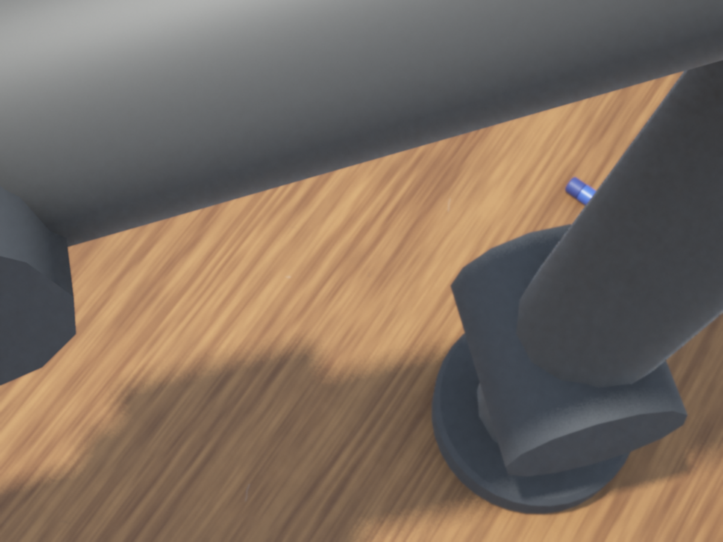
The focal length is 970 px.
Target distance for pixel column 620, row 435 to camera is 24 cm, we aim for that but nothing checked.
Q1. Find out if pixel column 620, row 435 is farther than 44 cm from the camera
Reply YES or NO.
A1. YES

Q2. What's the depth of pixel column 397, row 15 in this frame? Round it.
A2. 23 cm

